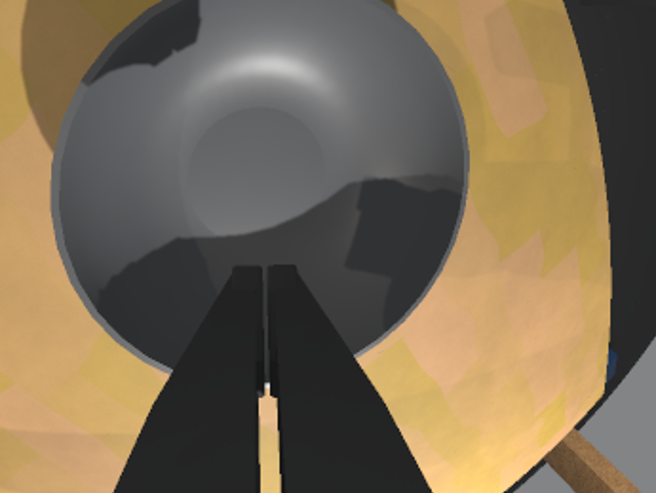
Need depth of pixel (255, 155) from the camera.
16.8cm

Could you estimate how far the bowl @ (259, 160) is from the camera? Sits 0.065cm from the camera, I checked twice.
0.065cm can't be right. It looks like about 17cm.

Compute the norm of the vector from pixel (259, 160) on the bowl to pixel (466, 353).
21.7cm

